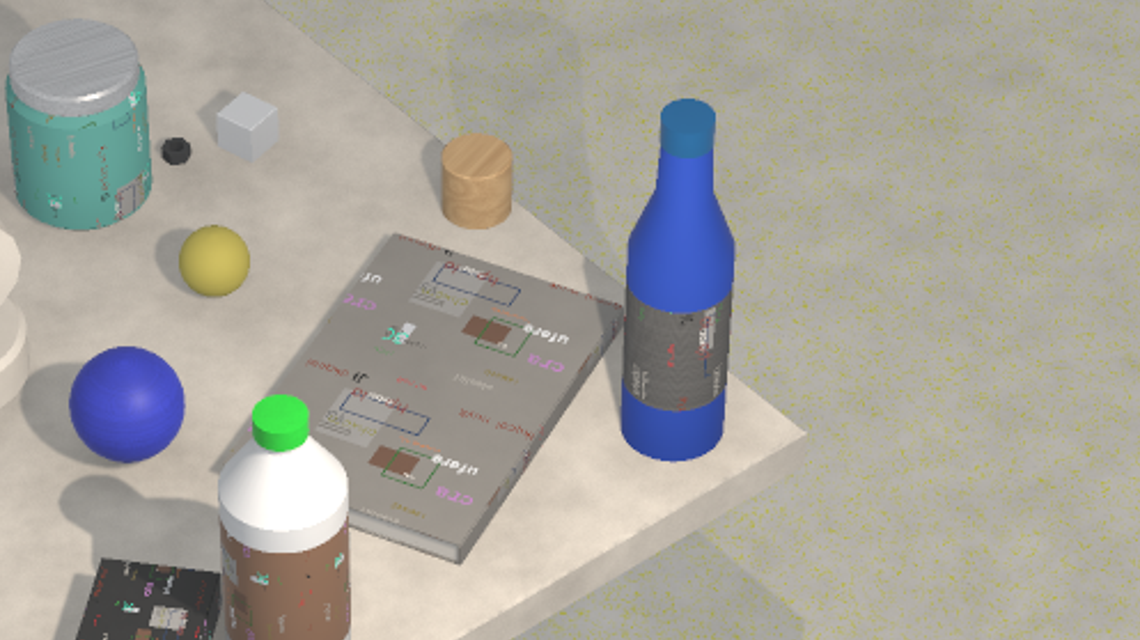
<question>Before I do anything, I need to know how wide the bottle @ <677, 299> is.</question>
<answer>approximately 0.06 m</answer>
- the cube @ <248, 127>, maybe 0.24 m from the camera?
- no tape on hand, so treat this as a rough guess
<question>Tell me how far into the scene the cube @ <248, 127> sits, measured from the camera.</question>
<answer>approximately 2.71 m</answer>
